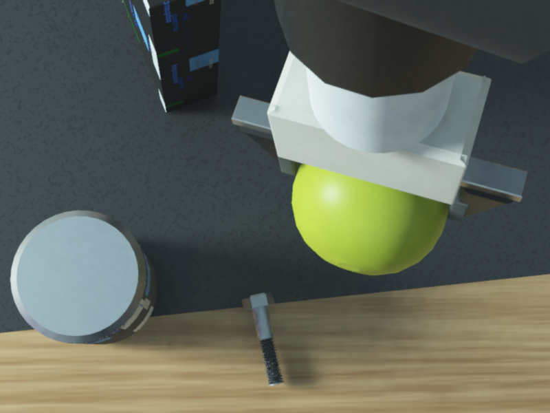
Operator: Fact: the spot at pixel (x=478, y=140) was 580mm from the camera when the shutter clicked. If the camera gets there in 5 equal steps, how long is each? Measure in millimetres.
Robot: 116 mm
